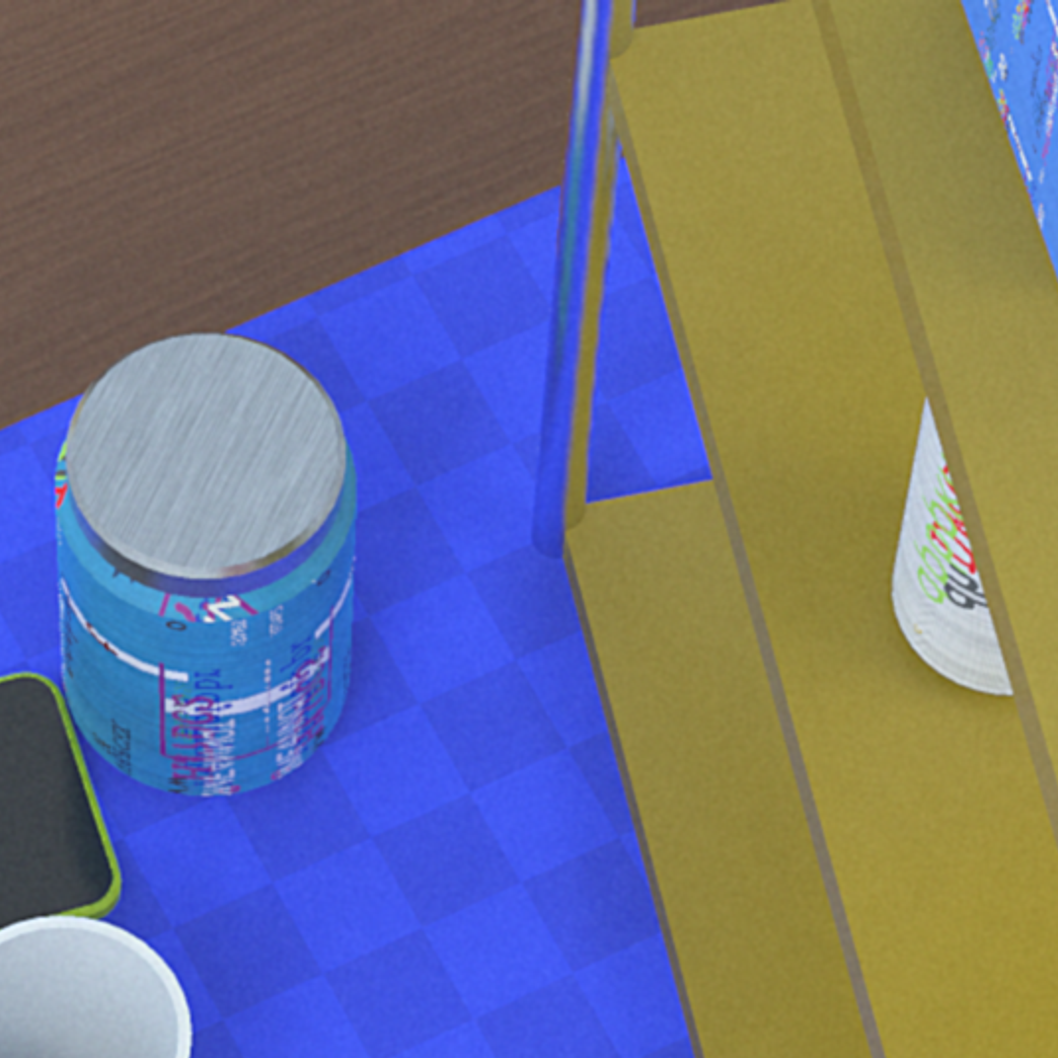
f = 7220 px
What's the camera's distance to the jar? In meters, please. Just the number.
1.82
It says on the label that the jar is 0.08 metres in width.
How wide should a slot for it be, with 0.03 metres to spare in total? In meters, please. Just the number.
0.11
